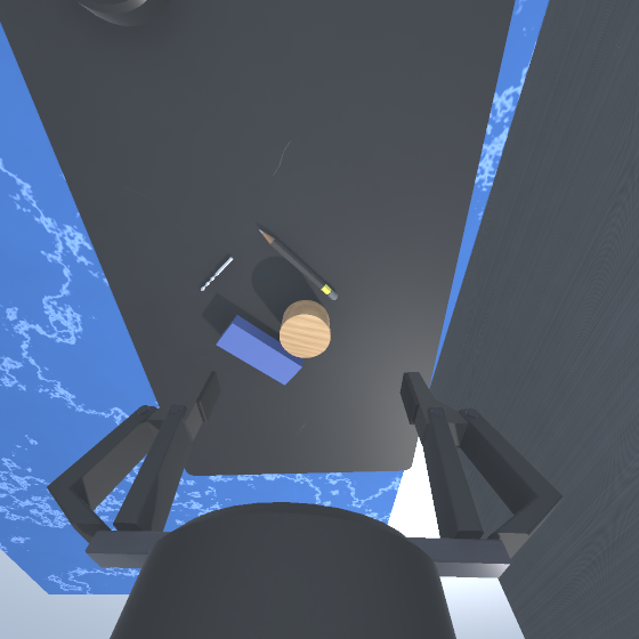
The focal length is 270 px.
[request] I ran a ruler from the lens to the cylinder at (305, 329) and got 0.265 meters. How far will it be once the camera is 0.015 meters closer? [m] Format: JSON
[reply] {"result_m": 0.25}
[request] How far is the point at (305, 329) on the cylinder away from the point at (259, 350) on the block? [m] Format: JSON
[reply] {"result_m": 0.063}
